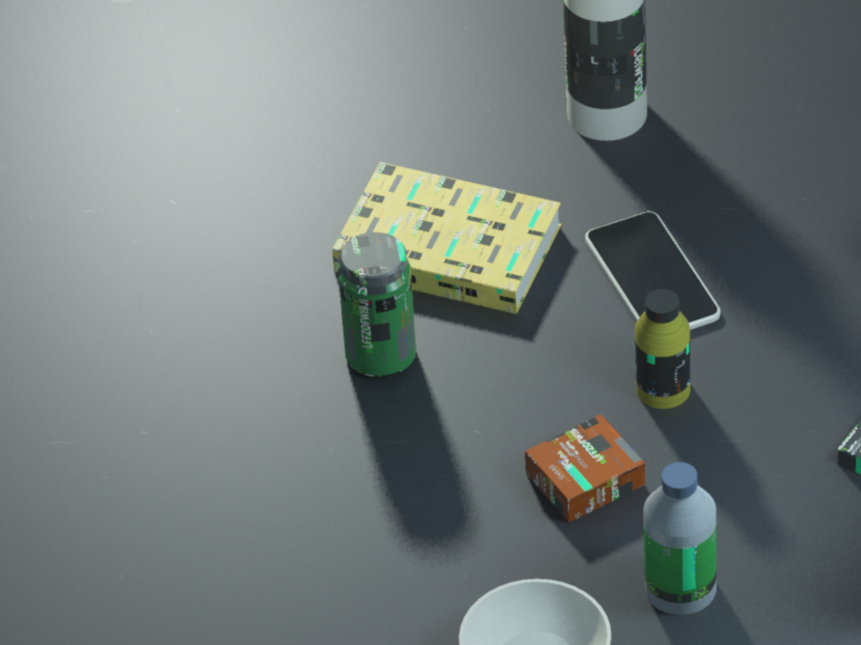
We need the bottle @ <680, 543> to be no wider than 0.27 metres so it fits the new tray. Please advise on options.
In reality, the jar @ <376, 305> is 0.06 metres wide.
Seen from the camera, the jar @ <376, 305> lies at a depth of 4 metres.
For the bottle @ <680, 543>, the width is 0.06 metres.
